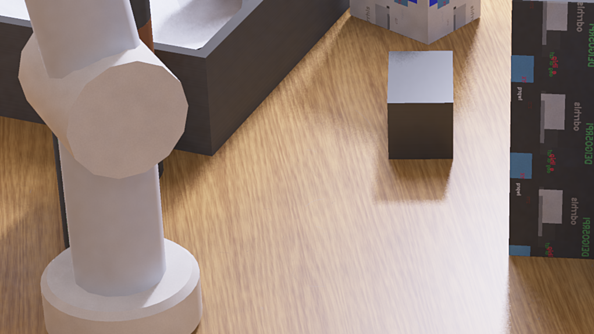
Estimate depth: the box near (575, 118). about 1.34 m
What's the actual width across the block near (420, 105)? about 0.04 m
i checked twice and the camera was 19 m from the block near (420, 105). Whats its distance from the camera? Roughly 1.48 m. The 19 m figure must have the wrong number or unit.
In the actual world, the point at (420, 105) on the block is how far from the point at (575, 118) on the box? about 0.17 m
